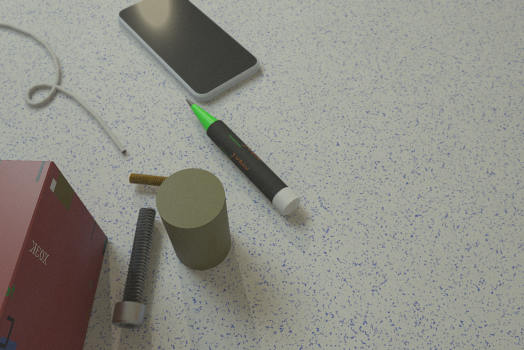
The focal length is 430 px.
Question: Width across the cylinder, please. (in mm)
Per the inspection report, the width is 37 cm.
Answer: It looks closer to 37 mm, so I'd double-check that 37 cm.

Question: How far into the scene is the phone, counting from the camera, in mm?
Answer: roughly 391 mm

